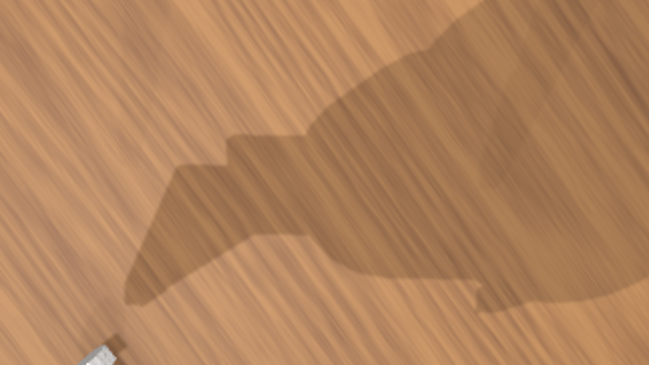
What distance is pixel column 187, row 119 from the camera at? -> 6.8 inches.
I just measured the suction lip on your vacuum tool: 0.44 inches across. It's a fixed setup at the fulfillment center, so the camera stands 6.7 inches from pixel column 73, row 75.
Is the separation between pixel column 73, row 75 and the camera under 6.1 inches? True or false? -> False.
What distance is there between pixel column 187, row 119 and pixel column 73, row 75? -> 1.2 inches.
